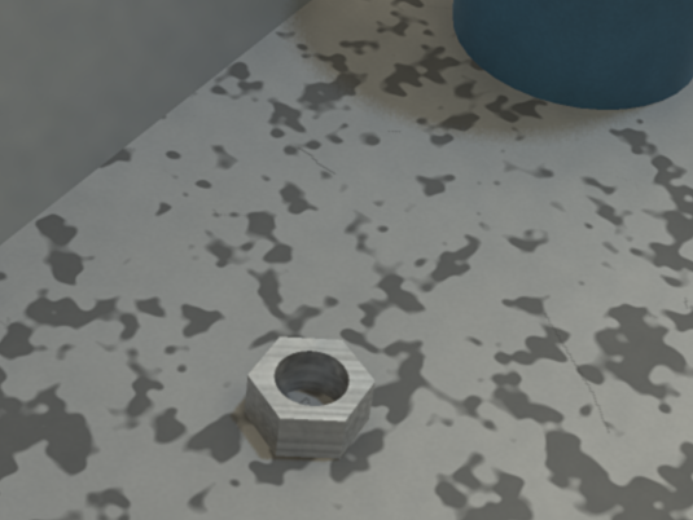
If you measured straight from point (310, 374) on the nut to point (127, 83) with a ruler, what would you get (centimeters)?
6.4 cm.
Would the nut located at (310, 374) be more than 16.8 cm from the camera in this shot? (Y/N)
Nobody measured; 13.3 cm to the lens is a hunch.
Y.
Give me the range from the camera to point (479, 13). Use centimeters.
30.2 cm.
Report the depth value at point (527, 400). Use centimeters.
24.7 cm.
